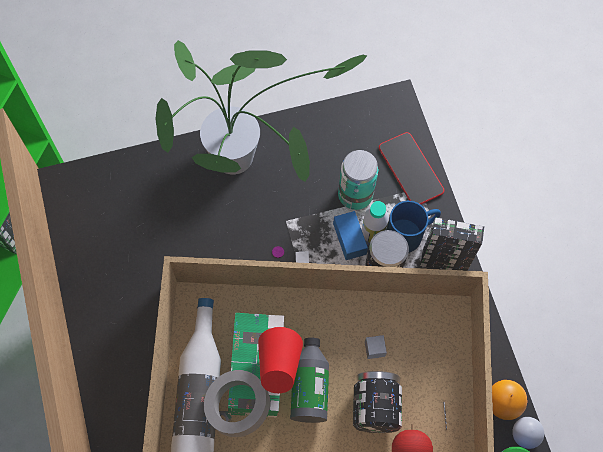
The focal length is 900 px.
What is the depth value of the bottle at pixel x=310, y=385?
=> The camera is separated from the bottle at pixel x=310, y=385 by 5 ft.
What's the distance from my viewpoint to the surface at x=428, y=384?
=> The surface at x=428, y=384 sits 6 ft from the camera.
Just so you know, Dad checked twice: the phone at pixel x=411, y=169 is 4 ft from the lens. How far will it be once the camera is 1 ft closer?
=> That comes to 3 ft.
